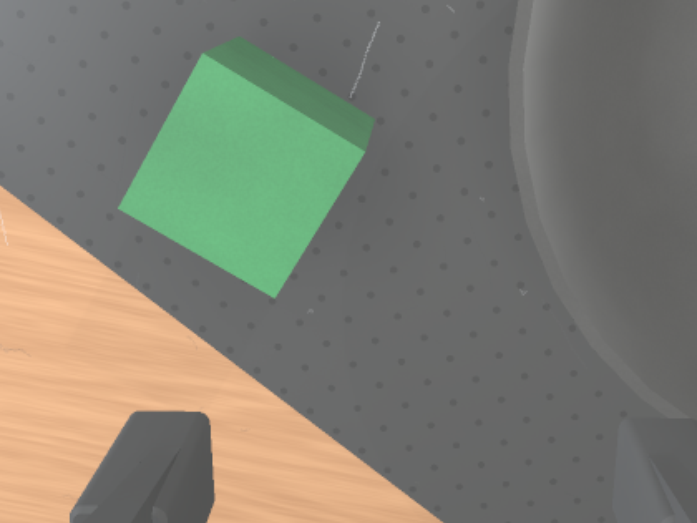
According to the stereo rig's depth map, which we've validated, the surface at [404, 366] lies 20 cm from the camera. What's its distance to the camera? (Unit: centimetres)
20 cm
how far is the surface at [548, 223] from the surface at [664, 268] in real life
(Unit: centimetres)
3.8 cm
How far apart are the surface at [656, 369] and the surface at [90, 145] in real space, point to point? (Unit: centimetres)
11.9 cm
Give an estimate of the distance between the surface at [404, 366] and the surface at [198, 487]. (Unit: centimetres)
13.3 cm
